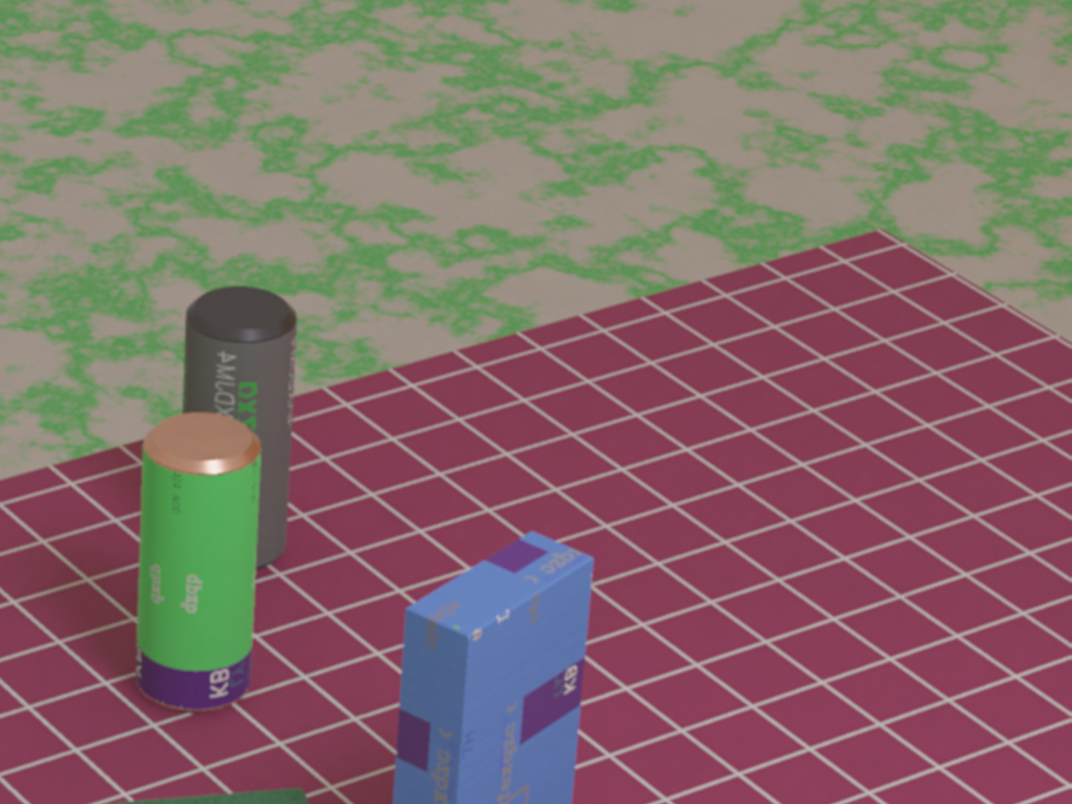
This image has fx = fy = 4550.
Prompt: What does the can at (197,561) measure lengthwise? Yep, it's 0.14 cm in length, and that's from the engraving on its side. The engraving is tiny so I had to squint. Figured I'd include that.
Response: Roughly 0.14m. The 0.14 cm figure must have the wrong number or unit.

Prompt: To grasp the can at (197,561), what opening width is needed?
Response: 0.05m.

